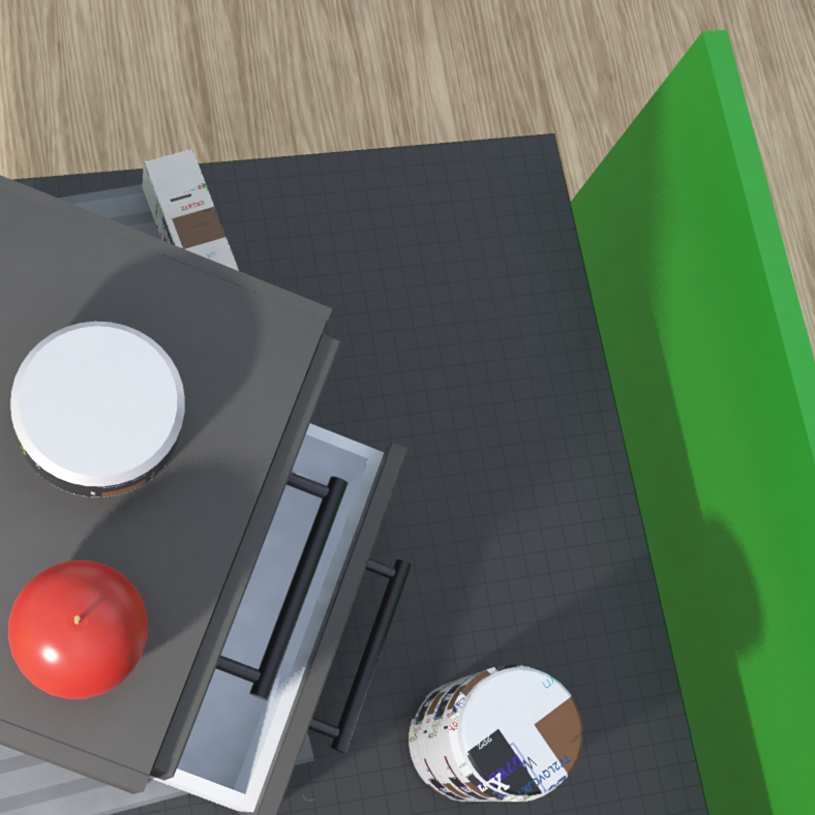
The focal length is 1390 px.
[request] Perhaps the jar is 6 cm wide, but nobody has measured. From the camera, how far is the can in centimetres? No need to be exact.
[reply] 68
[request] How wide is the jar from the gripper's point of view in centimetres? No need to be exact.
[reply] 8
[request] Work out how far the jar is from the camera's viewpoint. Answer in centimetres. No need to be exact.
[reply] 84
